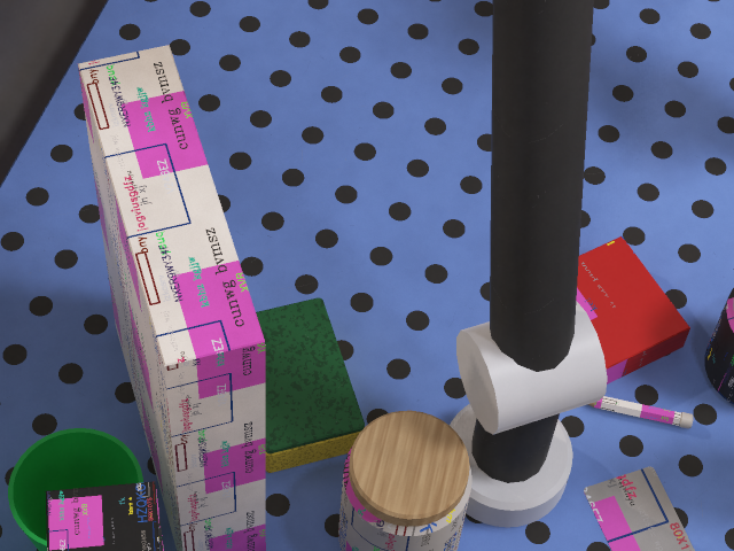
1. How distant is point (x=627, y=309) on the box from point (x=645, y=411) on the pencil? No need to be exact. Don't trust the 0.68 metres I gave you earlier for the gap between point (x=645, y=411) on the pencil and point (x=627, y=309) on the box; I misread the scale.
~0.08 metres
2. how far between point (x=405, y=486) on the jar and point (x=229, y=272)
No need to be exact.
~0.22 metres
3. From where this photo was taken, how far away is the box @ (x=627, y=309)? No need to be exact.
~1.26 metres
